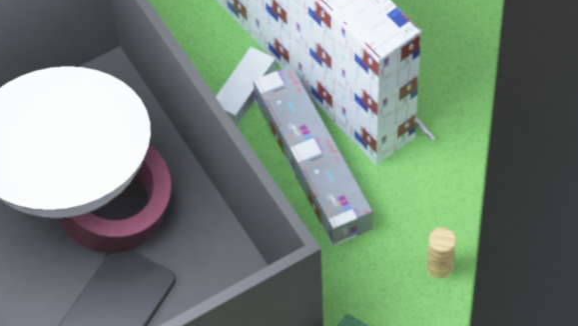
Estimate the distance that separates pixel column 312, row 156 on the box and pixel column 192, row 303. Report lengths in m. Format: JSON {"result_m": 0.19}
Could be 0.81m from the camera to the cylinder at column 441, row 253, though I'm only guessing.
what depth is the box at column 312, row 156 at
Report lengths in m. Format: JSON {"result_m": 1.76}
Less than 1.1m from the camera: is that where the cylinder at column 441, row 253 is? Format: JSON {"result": false}
